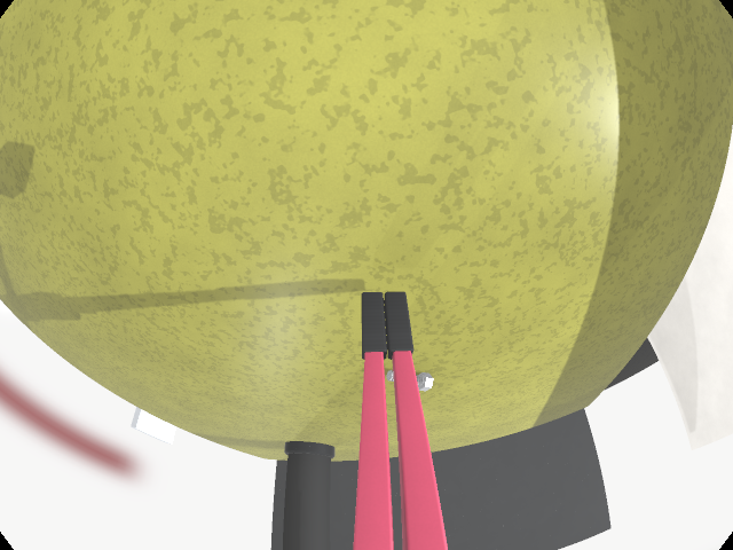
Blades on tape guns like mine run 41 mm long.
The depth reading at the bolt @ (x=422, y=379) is 195 mm.
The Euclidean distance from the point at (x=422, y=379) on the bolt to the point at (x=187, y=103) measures 213 mm.
